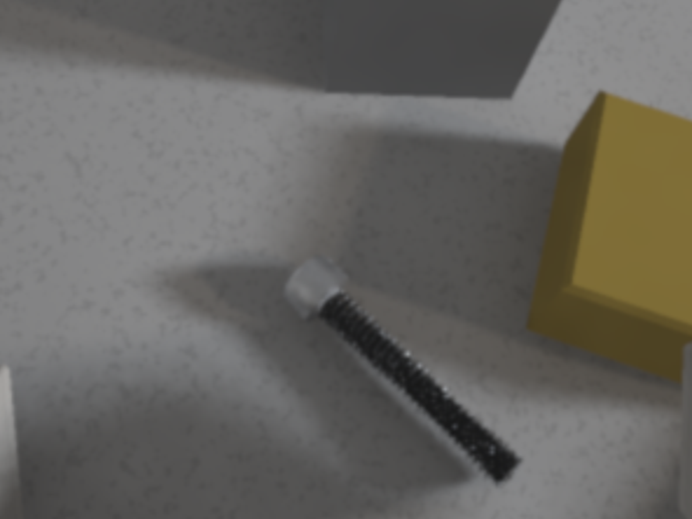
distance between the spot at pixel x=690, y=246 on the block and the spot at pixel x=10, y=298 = 0.102 m
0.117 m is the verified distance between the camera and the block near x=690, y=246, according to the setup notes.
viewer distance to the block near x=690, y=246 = 0.117 m
